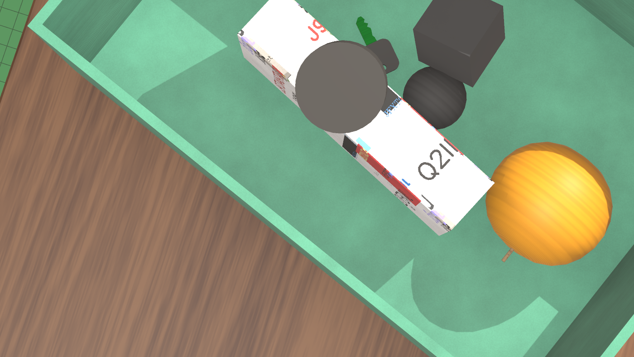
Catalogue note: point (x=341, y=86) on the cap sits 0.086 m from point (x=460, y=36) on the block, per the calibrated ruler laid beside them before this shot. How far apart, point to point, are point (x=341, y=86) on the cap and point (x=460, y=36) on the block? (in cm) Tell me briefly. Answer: According to the information above, 8.6 cm.
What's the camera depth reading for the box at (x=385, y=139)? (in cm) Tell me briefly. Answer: It's 82.2 cm away.
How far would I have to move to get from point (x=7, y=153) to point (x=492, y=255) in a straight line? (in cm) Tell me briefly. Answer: Straight line: 30 cm.
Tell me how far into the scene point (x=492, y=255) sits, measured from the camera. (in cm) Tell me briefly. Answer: The camera is 90 cm from point (x=492, y=255).
